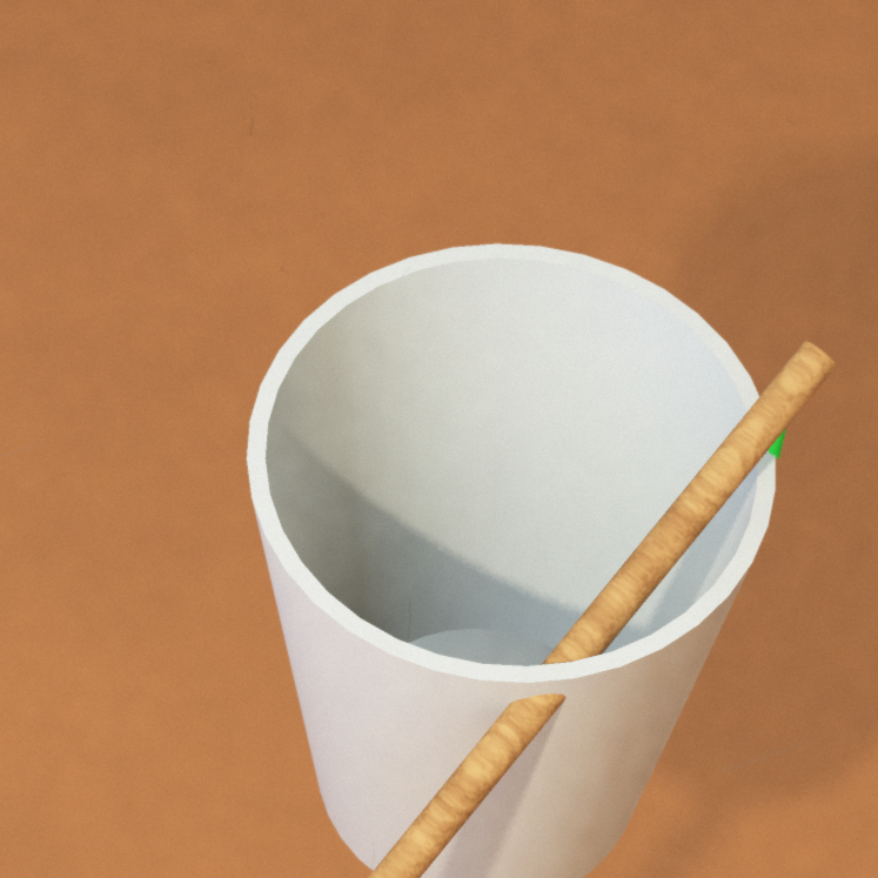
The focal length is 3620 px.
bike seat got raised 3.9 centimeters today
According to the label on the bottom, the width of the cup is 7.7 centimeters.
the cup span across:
7.7 centimeters
